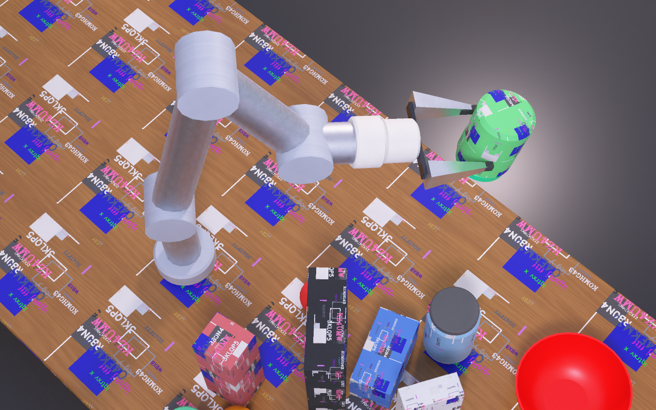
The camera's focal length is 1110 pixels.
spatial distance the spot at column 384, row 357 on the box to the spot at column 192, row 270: 0.36 m.
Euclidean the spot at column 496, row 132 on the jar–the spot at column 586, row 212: 1.15 m.
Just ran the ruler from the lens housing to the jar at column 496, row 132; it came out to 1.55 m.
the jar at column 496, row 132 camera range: 1.55 m.
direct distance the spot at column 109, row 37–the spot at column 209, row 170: 0.35 m.
